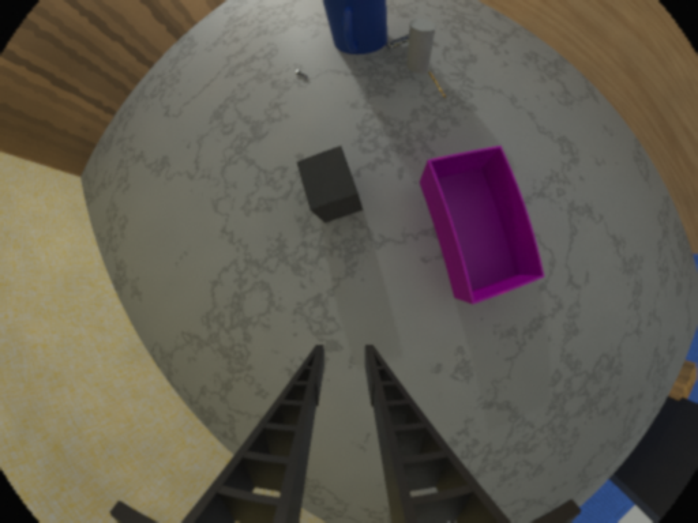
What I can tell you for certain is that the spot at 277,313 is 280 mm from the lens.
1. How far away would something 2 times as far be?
That comes to 560 mm.
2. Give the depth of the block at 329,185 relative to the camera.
It's 216 mm away.
